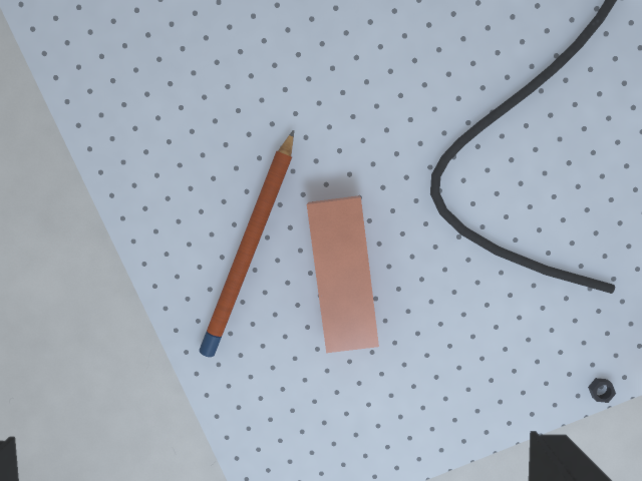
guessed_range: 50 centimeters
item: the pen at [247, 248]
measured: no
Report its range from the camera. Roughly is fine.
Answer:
Its depth is about 37 centimeters.
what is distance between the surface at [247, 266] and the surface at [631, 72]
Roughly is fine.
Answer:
Roughly 25 centimeters.
